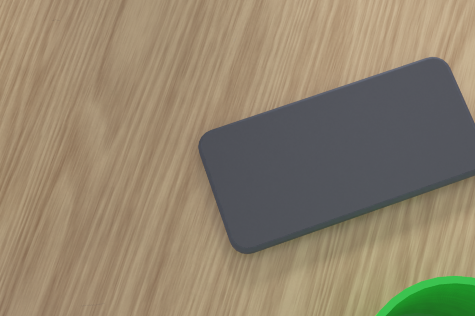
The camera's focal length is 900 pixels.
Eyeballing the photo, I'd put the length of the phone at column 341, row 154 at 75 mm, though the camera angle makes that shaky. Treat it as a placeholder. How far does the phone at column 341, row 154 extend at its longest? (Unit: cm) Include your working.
Depth ≈ 47.5 cm
Endpoints: (214, 197), (468, 110)
Apparent size = √((468 - 214)² + (197 - 110)²) = 268 px
Actual size = depth × apparent size / focal length = 47.5 × 268 / 900 = 14.1 cm
